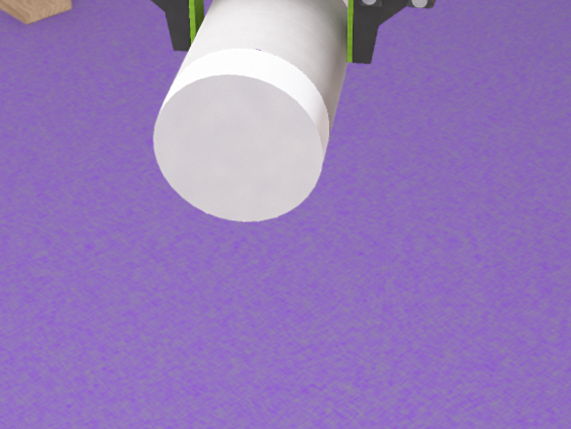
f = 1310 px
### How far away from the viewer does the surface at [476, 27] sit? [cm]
276.1 centimetres

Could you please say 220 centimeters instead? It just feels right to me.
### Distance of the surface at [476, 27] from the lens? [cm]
276.1 centimetres

